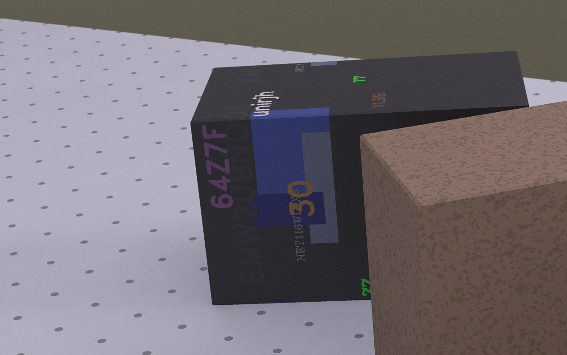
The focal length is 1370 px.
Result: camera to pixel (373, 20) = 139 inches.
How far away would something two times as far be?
278 inches

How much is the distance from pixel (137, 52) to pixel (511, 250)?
approximately 20.9 inches

